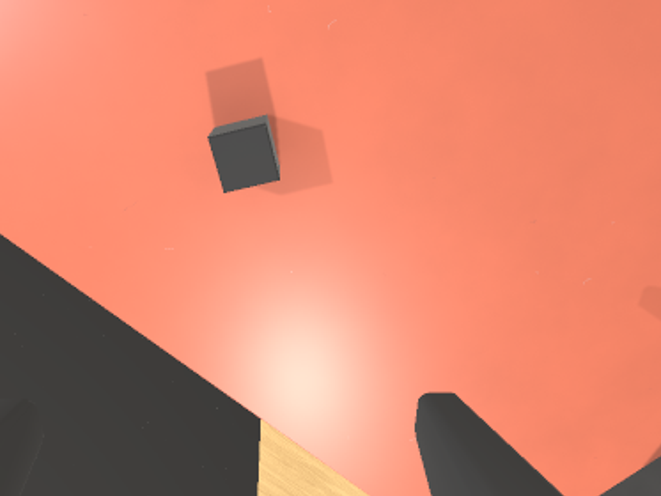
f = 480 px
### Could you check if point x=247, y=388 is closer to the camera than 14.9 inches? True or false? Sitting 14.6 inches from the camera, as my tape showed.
True.

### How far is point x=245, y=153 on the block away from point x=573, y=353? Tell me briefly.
11.2 inches

